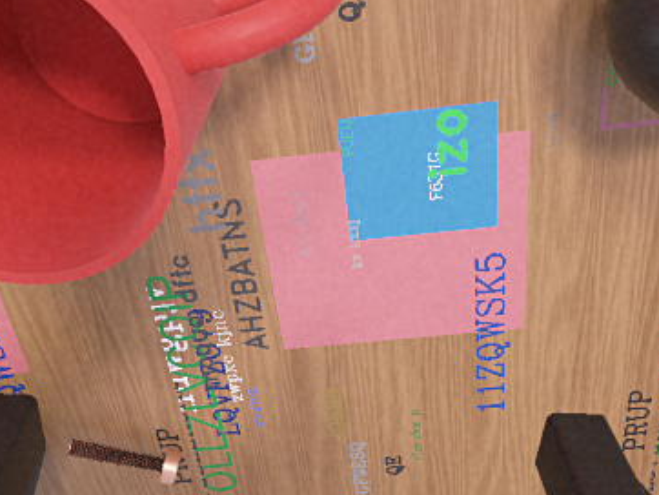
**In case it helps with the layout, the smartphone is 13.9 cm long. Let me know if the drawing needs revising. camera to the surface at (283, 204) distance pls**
Approx. 26.3 cm

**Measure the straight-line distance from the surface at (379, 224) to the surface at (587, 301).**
Approx. 9 cm

